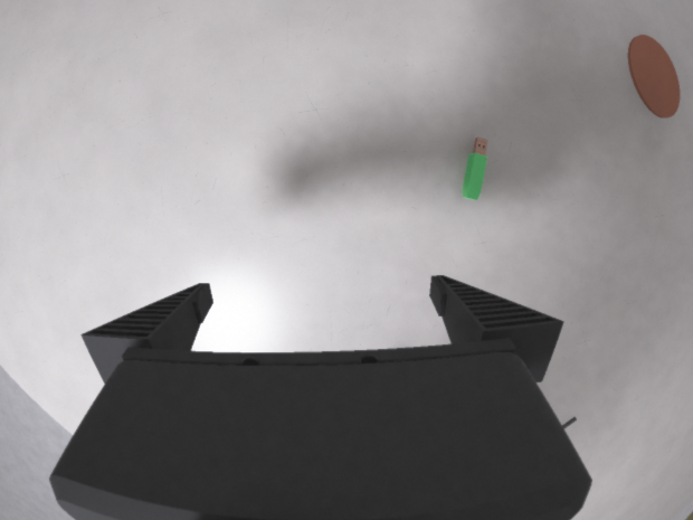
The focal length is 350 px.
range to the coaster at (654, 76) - 21.5 centimeters.
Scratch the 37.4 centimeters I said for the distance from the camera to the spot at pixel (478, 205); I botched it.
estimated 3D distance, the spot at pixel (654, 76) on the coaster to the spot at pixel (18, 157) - 60.6 centimeters.
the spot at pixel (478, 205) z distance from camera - 23.7 centimeters.
